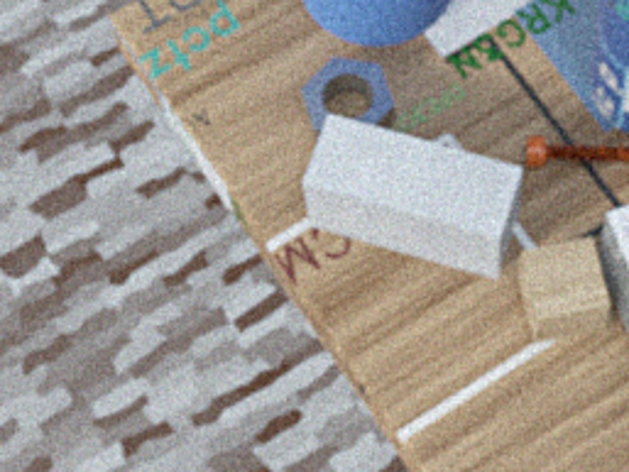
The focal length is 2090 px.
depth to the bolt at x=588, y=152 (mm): 804
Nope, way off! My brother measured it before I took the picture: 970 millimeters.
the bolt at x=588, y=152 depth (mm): 970
